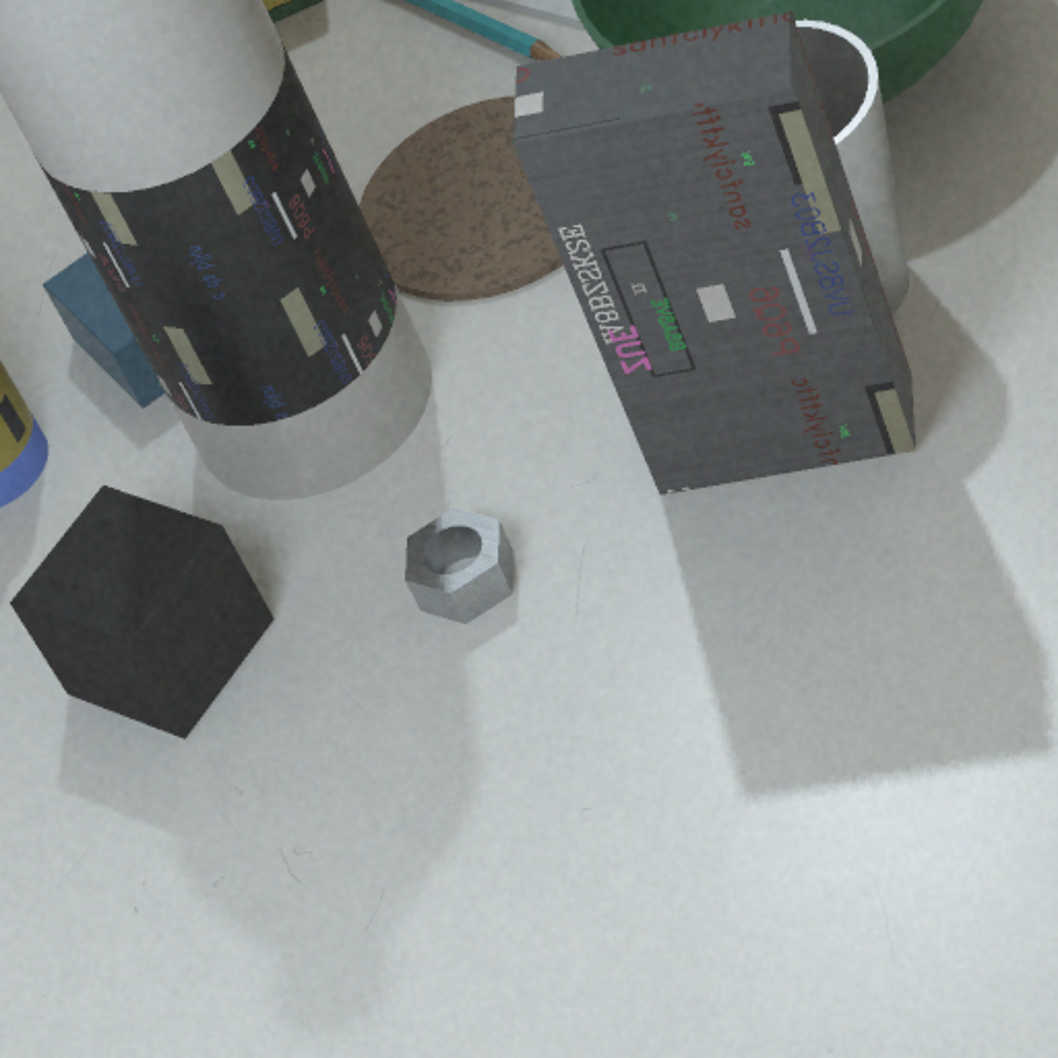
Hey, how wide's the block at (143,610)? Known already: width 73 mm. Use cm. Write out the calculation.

Real span ≈ 7.3 cm (as stated)
No estimate is needed, so the answer is 7.3 cm.
